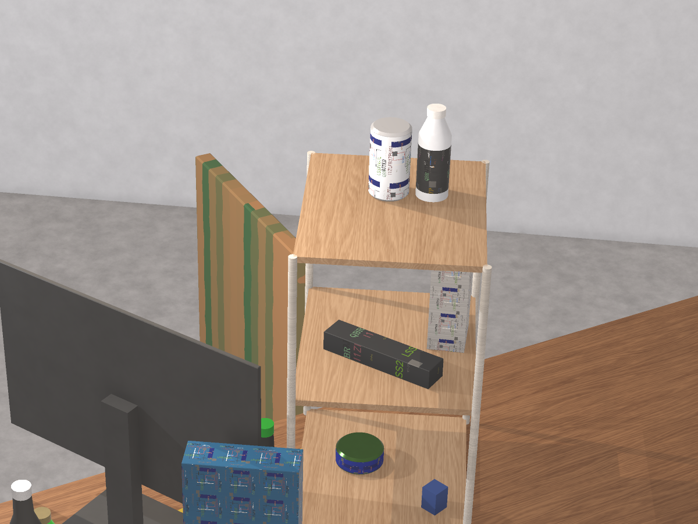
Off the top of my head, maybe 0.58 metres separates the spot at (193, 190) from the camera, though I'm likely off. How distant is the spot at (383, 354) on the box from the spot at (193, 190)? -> 3 metres
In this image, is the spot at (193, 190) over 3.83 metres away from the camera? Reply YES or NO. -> YES
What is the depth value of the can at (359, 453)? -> 2.94 metres
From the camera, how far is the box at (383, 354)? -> 2.74 metres
